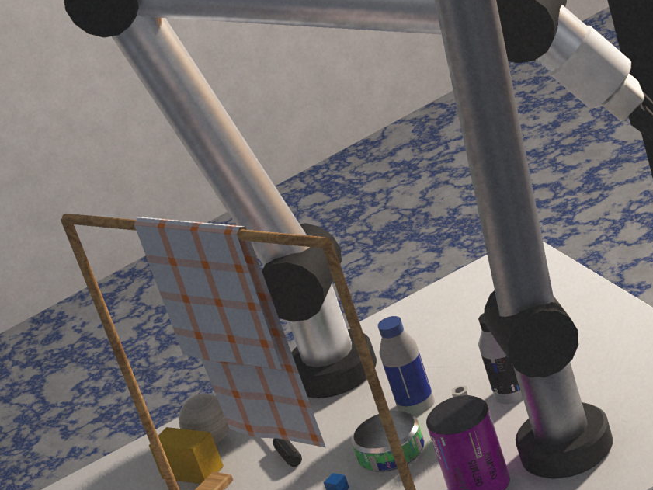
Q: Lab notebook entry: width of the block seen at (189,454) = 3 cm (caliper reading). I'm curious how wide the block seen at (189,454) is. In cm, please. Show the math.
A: Real size ≈ 3.0 cm (as stated)
So the width is 3.0 cm.
